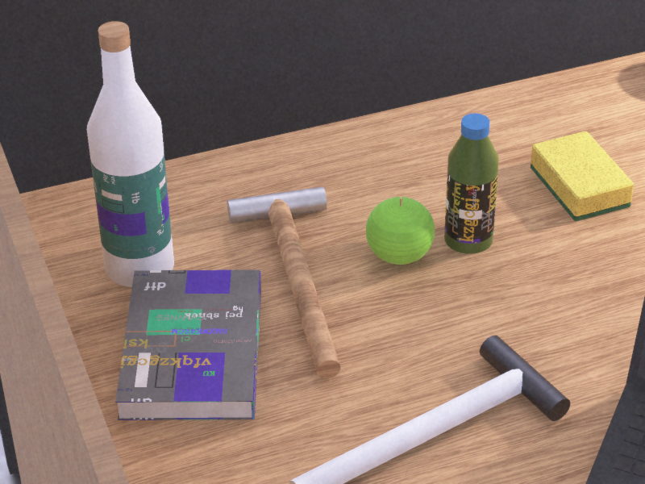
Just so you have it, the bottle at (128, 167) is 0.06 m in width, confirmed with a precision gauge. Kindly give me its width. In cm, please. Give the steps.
Real size = 6.0 cm (as stated)
So the width is 6.0 cm.
